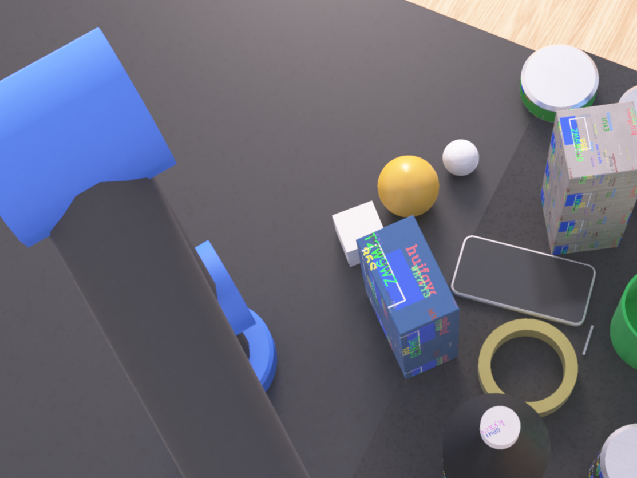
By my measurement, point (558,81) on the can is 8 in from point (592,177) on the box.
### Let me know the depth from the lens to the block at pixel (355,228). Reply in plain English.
39.5 in.

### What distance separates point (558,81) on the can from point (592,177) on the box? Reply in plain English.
It comes to 8 in.

